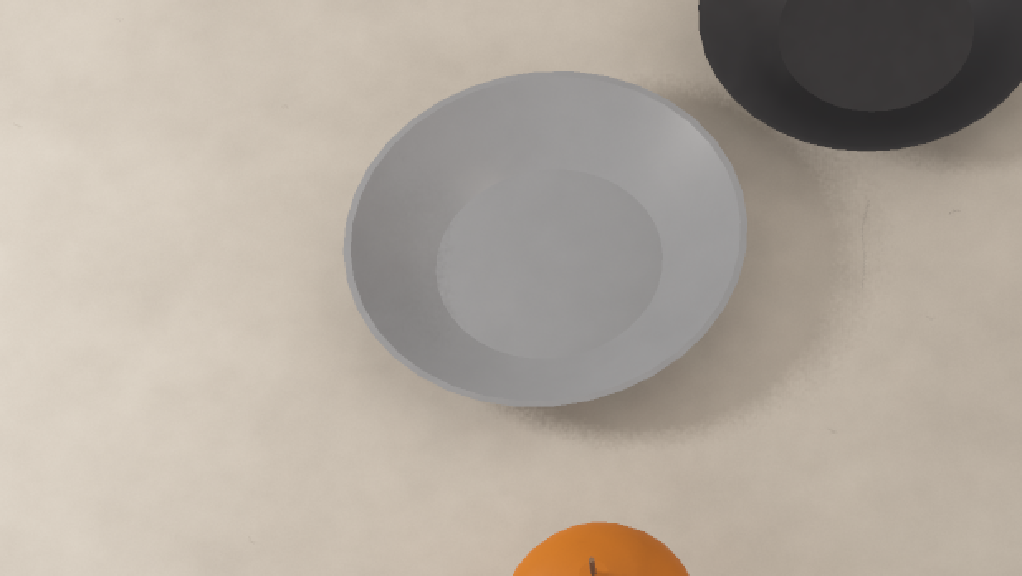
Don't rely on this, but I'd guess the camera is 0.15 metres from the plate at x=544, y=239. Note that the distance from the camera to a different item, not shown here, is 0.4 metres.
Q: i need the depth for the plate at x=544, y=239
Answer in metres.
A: 3.19
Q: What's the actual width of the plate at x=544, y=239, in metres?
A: 0.17
